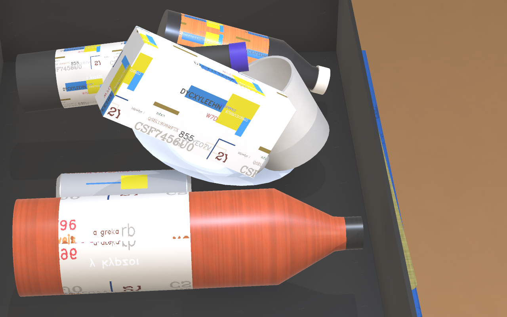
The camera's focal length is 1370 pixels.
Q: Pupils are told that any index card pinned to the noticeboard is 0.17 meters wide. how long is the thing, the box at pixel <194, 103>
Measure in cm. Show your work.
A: Distance ≈ 128.5 cm
Edge pixels: (112, 67), (276, 142)
Apparent size = √((276 − 112)² + (142 − 67)²) = 180 px
Real size = distance × apparent size ÷ focal length = 128.5 × 180 ÷ 1370 = 16.9 cm
